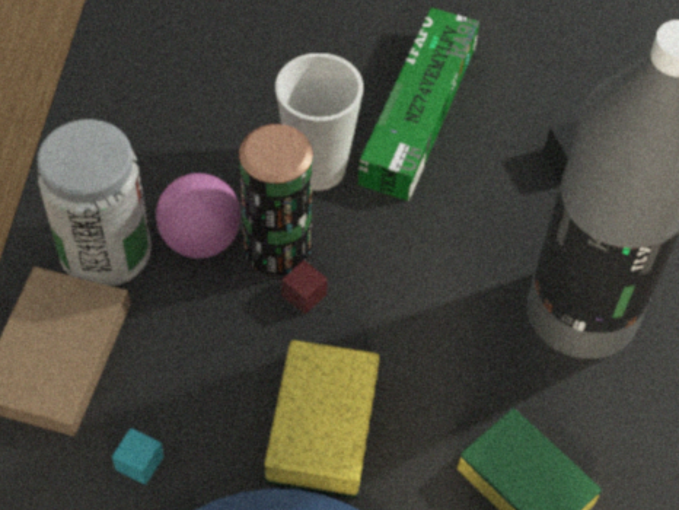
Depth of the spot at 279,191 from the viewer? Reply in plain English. Looks like 0.942 m.
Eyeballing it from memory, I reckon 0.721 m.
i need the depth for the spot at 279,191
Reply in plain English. Looks like 0.942 m.
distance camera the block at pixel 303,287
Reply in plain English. The camera is 1.008 m from the block at pixel 303,287.
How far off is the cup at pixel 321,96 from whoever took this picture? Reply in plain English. Approximately 1.066 m.
